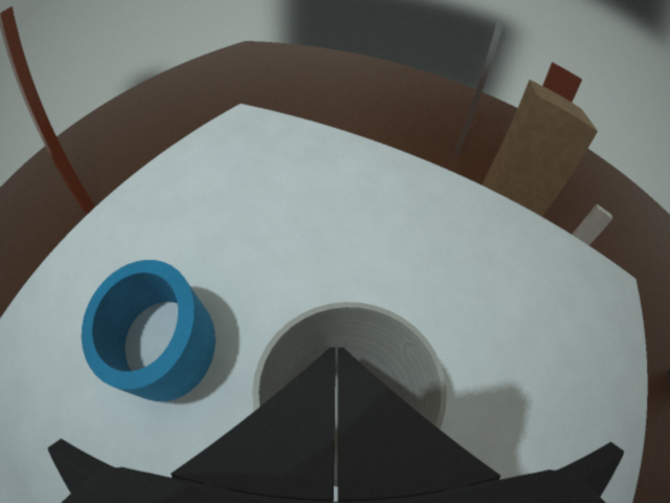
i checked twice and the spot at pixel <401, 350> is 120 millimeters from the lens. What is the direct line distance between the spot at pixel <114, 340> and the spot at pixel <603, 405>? I get 374 millimeters.
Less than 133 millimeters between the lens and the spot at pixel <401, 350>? yep
